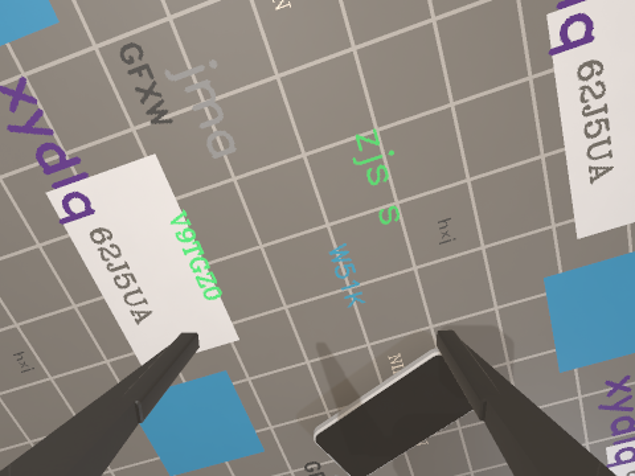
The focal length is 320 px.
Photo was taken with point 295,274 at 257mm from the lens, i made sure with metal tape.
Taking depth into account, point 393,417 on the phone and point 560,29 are 322mm apart.
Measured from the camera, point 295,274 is 257mm away.
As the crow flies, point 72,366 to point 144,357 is 66mm.
